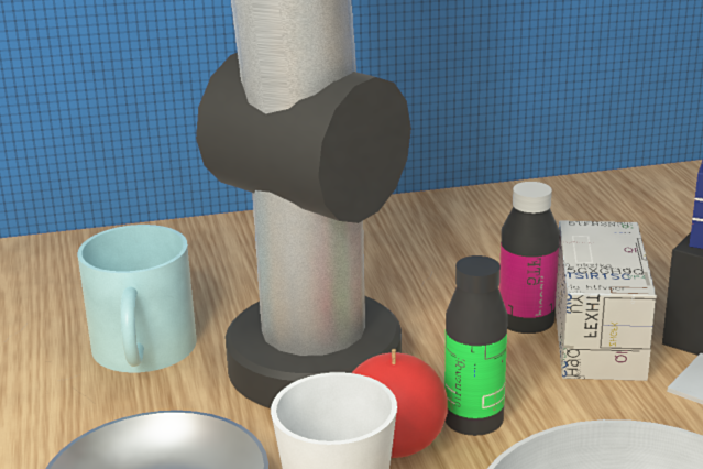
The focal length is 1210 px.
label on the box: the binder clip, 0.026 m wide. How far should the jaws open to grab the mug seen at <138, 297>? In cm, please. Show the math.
Distance: about 90.5 cm
Opposite edges: (84, 303), (192, 293)
Size in the image = sqrt((192 - 84)^2 + (303 - 293)^2) = 108 px
Physical size = distance * size in the image / focal length = 90.5 * 108 / 1210 = 8.1 cm
